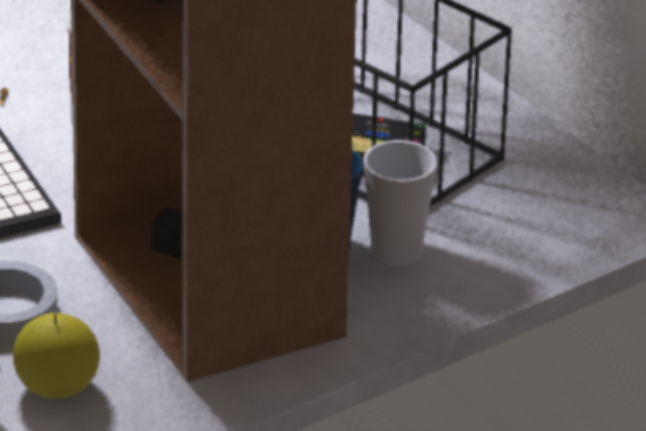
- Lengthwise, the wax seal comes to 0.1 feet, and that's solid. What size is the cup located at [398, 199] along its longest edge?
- 0.4 feet
